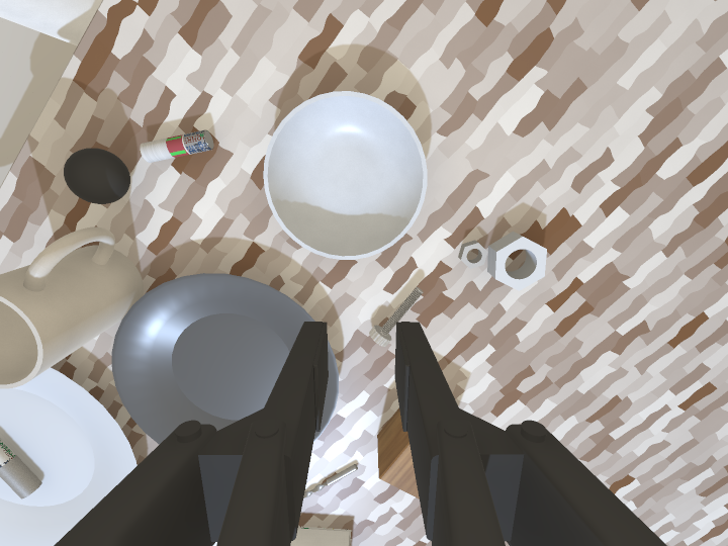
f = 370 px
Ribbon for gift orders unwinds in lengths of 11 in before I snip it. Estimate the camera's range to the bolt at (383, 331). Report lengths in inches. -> 12.4
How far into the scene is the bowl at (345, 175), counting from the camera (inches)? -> 11.2
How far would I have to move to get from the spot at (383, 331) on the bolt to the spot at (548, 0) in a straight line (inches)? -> 10.5
